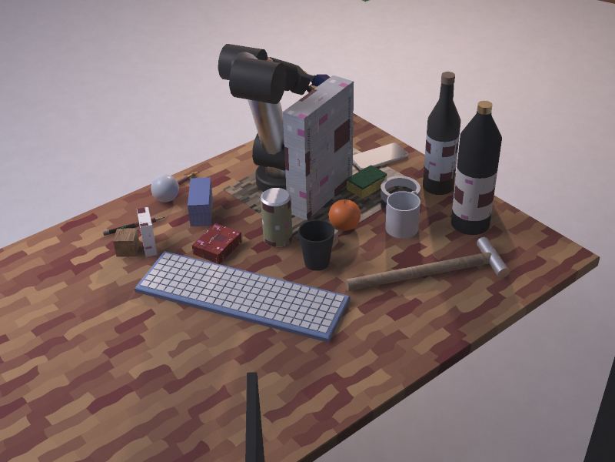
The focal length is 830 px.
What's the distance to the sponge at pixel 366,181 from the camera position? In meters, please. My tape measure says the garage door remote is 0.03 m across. 2 m
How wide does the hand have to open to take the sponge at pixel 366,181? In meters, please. 0.06 m
